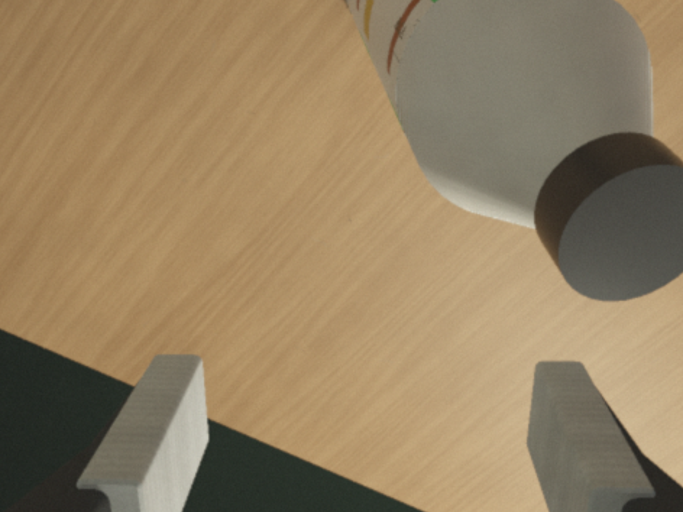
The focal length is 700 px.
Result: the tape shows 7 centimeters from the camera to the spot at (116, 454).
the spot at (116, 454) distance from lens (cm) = 7
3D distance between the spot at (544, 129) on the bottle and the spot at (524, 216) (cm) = 1.5
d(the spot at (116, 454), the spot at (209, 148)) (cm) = 16.8
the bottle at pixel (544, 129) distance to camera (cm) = 10.2
